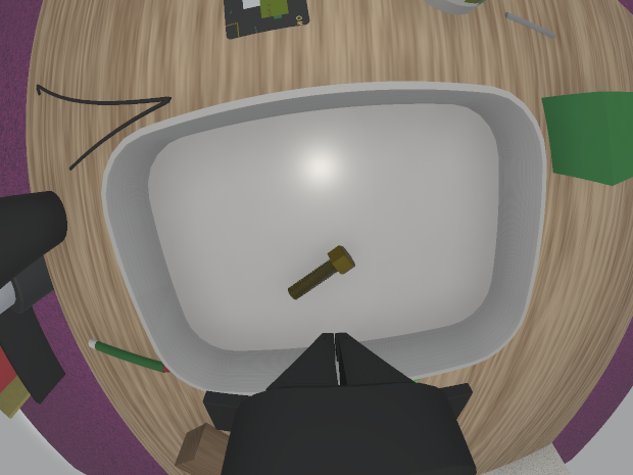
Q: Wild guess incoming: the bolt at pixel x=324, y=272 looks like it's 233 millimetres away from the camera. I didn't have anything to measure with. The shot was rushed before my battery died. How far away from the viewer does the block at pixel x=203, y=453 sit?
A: ~210 millimetres.
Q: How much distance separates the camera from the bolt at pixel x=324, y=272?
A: ~169 millimetres.
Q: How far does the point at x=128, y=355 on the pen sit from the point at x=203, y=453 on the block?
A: ~131 millimetres.
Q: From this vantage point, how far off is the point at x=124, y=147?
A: ~112 millimetres.
